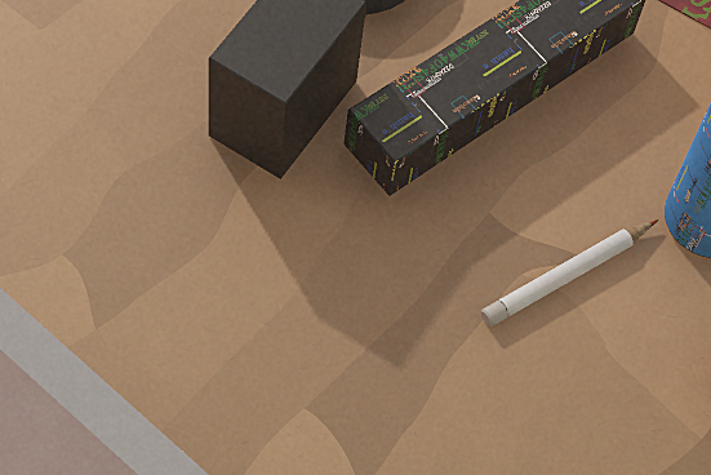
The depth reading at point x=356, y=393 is 97.4 centimetres.
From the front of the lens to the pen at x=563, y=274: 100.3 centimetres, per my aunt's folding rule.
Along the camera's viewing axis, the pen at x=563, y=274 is 100.3 centimetres out.
